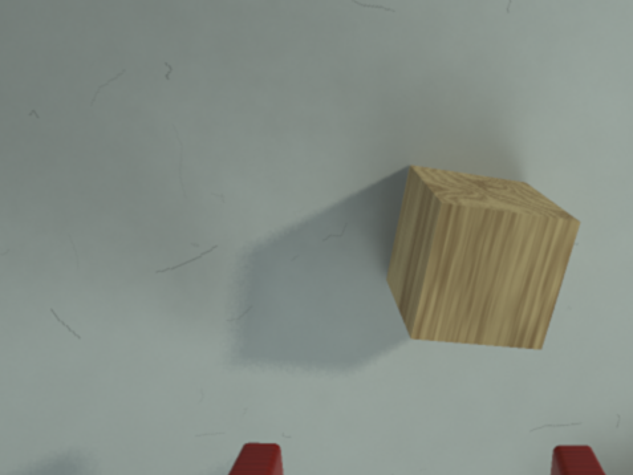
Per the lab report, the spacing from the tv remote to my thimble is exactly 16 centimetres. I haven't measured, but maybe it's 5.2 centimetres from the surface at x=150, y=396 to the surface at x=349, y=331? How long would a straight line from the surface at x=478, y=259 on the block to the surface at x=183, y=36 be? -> 7.4 centimetres.
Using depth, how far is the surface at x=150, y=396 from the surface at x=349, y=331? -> 5.1 centimetres.
